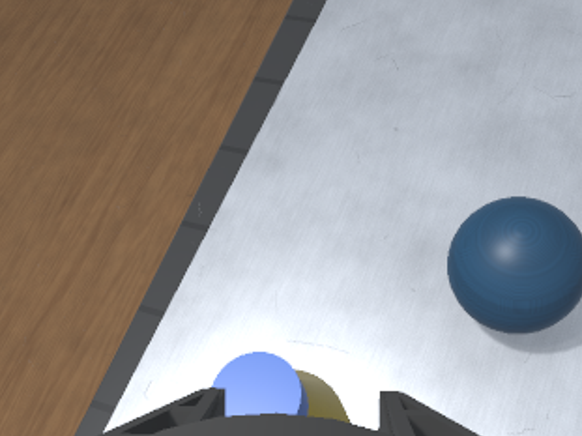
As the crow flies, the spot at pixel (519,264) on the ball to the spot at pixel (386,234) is 106mm.
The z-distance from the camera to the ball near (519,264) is 305mm.
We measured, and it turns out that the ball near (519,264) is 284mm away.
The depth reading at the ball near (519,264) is 284mm.
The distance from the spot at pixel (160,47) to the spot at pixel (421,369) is 1165mm.
